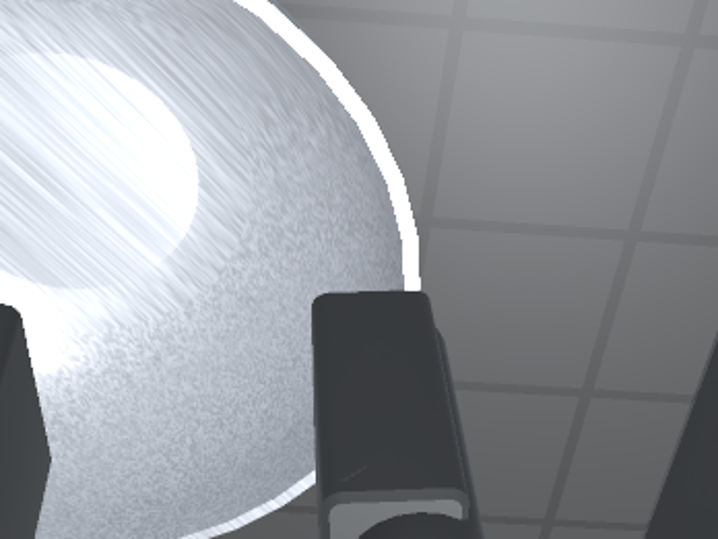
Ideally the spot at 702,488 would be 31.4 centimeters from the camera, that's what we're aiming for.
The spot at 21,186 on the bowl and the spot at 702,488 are 103.1 centimeters apart.
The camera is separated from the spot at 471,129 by 26 centimeters.
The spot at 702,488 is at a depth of 116.7 centimeters.
